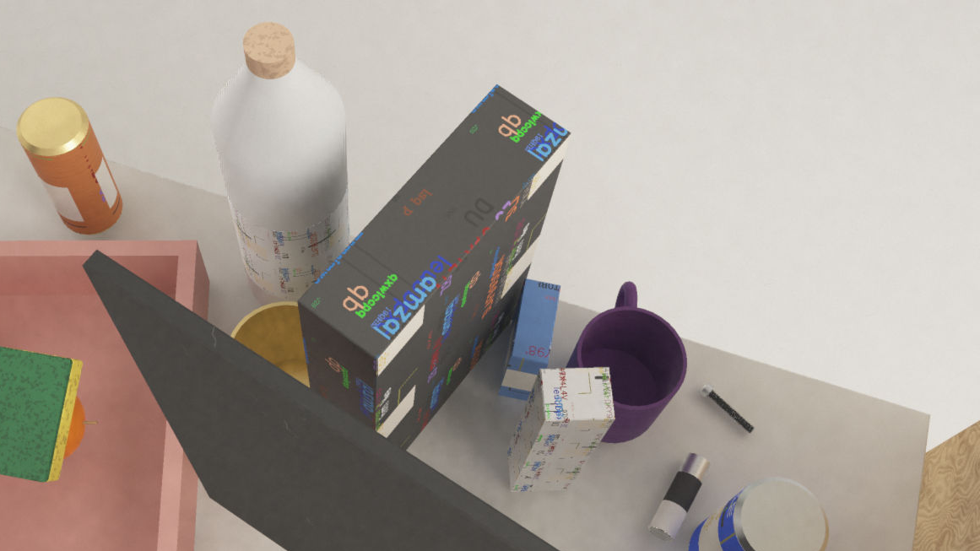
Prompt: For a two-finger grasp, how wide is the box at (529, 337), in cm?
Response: 3 cm or so.

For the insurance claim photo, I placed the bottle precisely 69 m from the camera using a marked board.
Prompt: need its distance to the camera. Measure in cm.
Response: It looks closer to 69 cm, so I'd double-check that 69 m.

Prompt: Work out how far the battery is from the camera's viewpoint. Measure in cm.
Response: It's roughly 84 cm from the lens.

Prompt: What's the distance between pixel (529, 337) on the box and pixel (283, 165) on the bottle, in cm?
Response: I get 24 cm.

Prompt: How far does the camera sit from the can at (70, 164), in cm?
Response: Approximately 82 cm.

